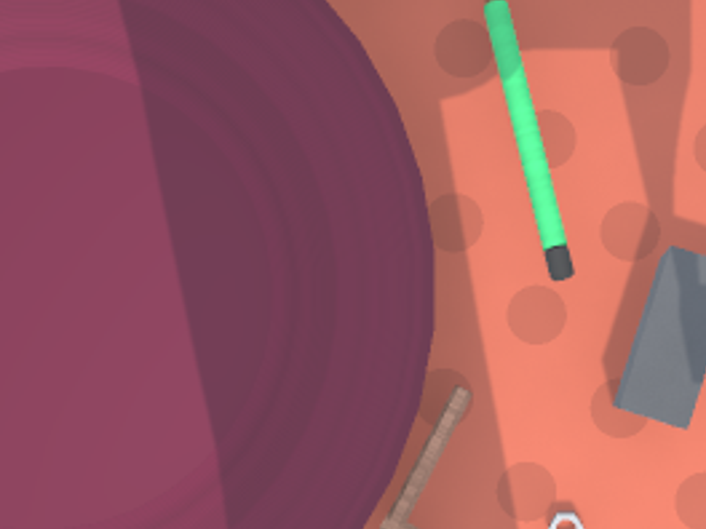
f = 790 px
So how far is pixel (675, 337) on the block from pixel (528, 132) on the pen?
about 7.8 cm
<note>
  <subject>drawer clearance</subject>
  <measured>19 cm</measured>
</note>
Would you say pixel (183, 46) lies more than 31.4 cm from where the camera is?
no
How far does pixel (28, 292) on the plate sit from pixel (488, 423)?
about 15.1 cm
